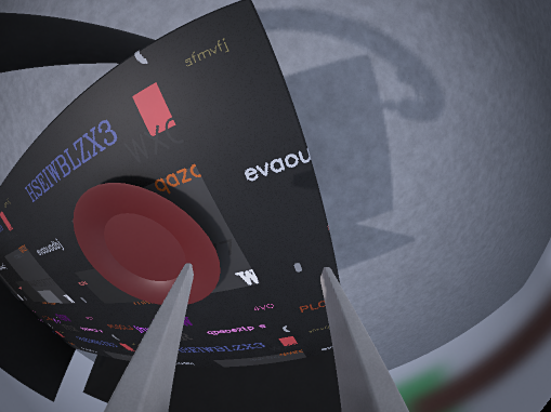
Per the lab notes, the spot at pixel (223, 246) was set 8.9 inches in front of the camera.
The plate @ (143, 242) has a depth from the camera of 8.4 inches.
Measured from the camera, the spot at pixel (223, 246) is 8.9 inches away.
